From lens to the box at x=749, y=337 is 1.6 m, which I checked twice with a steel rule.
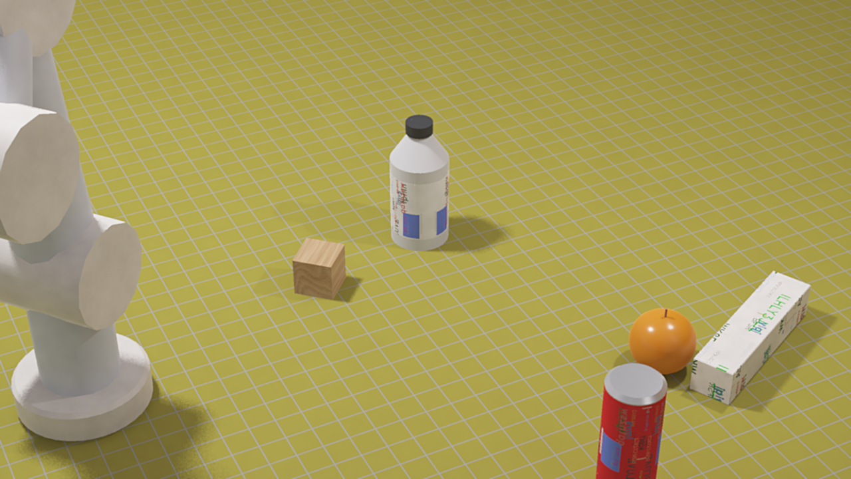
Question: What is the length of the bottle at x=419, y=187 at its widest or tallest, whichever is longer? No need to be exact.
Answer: 0.2 m

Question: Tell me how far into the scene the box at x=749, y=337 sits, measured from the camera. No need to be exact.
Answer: 1.6 m

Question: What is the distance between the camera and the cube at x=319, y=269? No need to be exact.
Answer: 1.7 m

